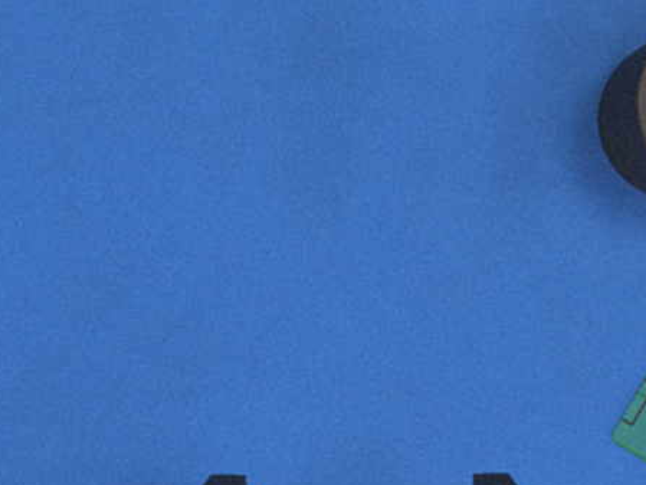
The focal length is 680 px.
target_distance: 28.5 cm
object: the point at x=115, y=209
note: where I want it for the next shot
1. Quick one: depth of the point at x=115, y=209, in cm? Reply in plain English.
Depth: 23.3 cm.
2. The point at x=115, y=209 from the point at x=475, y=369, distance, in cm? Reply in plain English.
13.3 cm
